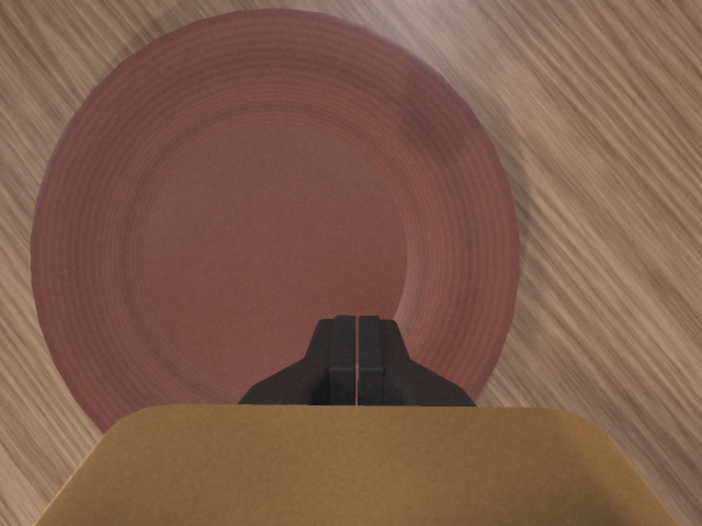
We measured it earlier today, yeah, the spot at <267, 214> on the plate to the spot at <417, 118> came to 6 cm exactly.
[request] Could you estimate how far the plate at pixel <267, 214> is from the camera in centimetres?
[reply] 16 cm
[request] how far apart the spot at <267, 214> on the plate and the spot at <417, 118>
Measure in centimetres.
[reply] 6 cm
